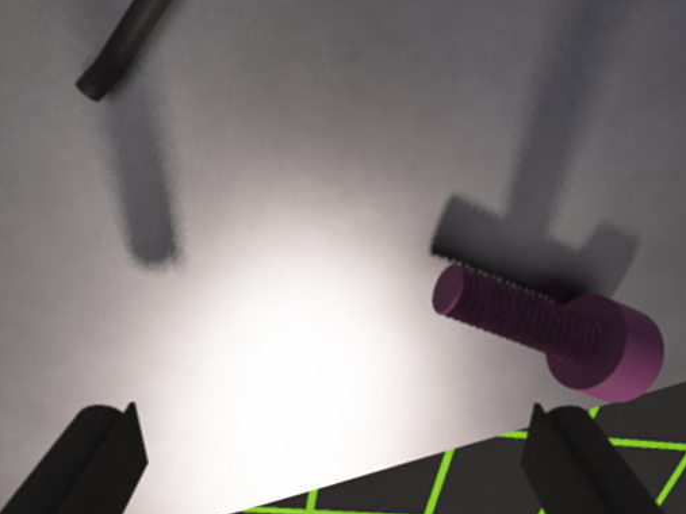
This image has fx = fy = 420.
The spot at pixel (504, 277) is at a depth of 13.7 centimeters.
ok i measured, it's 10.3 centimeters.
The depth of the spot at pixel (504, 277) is 10.3 centimeters.
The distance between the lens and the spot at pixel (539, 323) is 9 centimeters.
